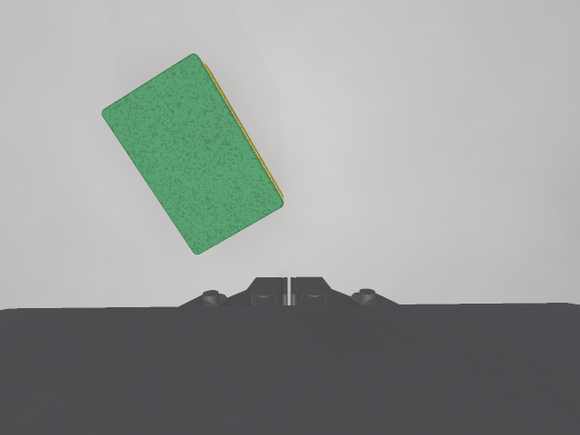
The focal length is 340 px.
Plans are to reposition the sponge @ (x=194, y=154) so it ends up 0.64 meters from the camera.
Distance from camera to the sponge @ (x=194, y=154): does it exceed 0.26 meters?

no

